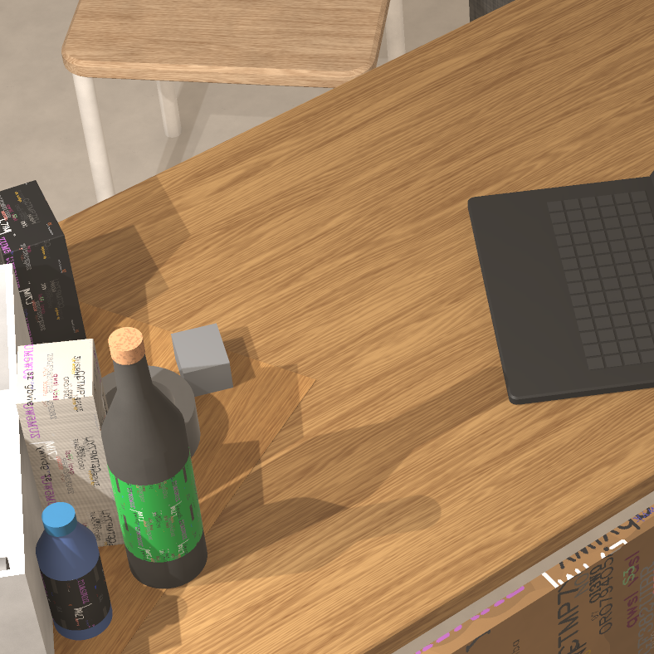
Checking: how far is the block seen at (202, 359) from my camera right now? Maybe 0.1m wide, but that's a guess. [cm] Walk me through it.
True size ≈ 5.1 cm
Endpoints: (178, 366), (226, 354)
Size in the image = √((226 - 178)² + (366 - 354)²) = 49 px
Focal length ≈ 2280 px
Depth = focal length × true size / size in the image = 2280 × 5.1 / 49 = 237.3 cm
